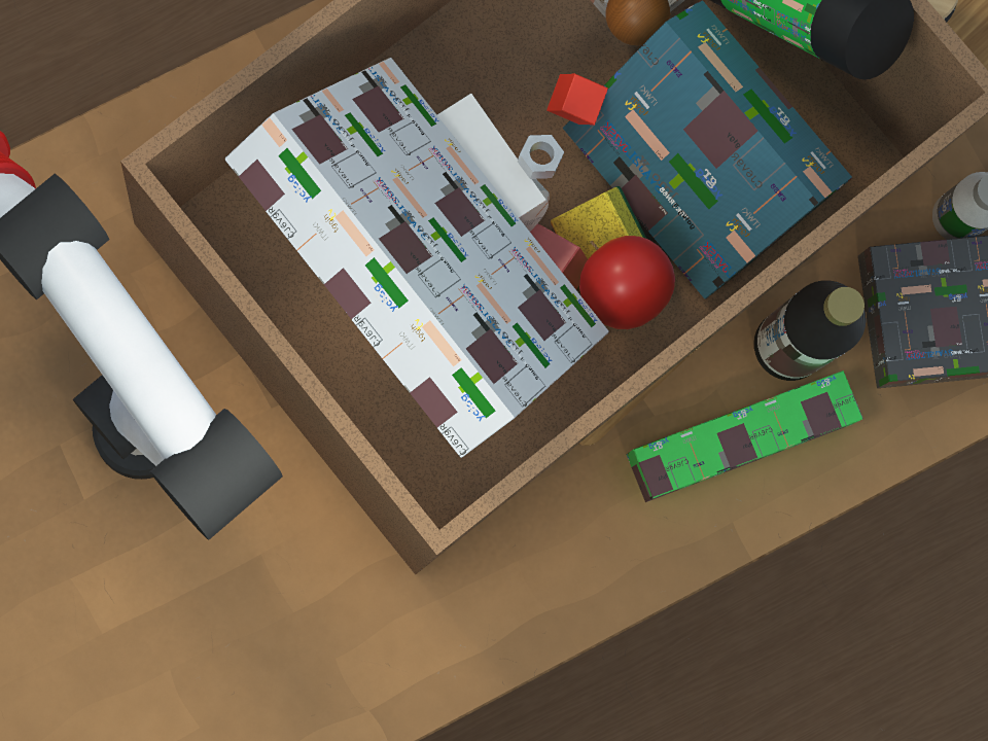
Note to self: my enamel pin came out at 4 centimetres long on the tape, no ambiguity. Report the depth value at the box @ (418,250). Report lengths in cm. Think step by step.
Actual size ≈ 28.9 cm
Edges: (301, 100), (536, 397)
Size in the image = √((536 − 301)² + (397 − 100)²) = 379 px
Focal length ≈ 2210 px
Depth = focal length × actual size ÷ size in the image = 2210 × 28.9 ÷ 379 = 168.5 cm
